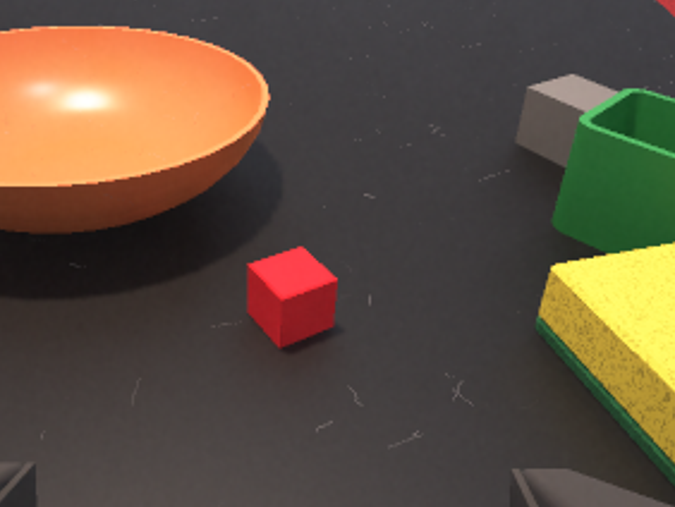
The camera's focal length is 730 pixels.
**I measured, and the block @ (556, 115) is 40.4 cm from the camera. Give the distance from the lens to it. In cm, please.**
40.4 cm

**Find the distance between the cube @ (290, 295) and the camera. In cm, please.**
26 cm

